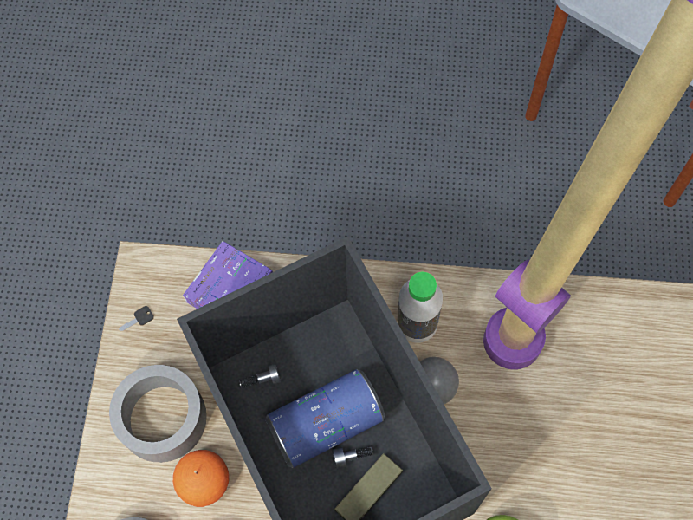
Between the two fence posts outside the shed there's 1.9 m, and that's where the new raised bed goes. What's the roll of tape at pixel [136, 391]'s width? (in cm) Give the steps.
Distance from the camera ≈ 110.8 cm
Endpoints: (124, 379), (192, 447)
Size in pixels = √((192 − 124)² + (447 − 379)²) = 96 px
Focal length ≈ 970 px
True size = distance from the camera × size in pixels / focal length = 110.8 × 96 / 970 = 11.0 cm
